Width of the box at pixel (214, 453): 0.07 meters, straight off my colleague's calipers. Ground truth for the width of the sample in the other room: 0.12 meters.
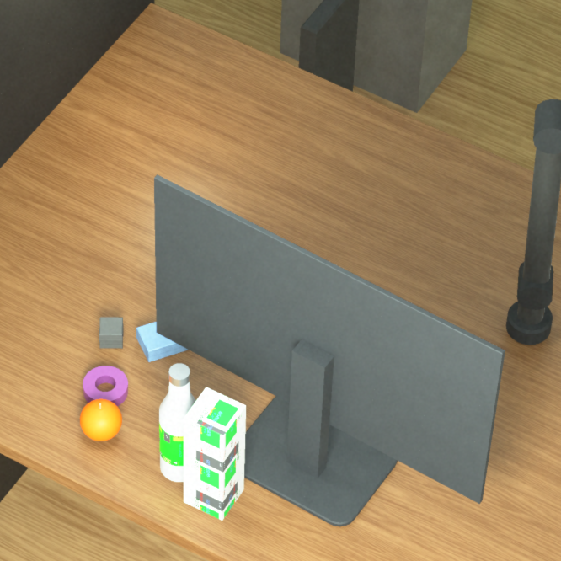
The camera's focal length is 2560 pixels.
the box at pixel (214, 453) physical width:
0.07 meters
